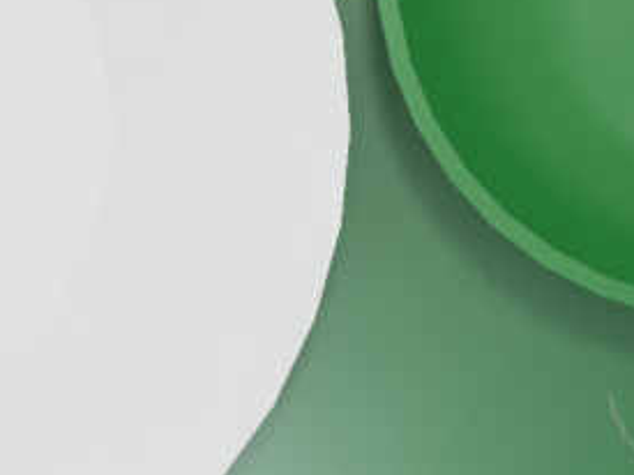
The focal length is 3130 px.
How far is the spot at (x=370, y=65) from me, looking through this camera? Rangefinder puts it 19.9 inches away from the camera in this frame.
Depth: 19.9 inches.
